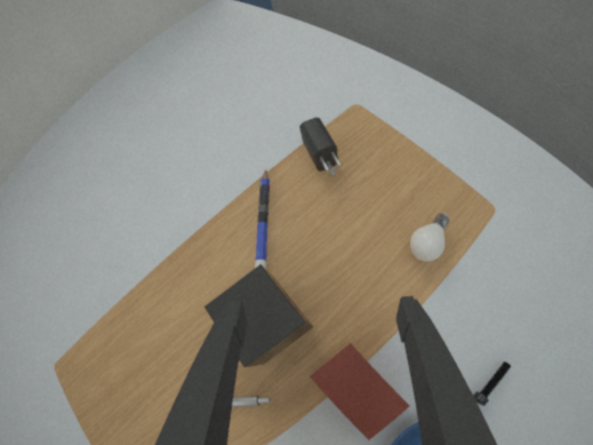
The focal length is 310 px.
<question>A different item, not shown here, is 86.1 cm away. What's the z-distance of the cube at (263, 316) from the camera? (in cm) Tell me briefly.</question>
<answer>Somewhere near 22 cm.</answer>
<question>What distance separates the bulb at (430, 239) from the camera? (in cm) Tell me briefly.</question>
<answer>Estimated at 24.7 cm.</answer>
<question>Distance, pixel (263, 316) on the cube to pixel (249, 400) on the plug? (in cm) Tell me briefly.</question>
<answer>Roughly 9 cm.</answer>
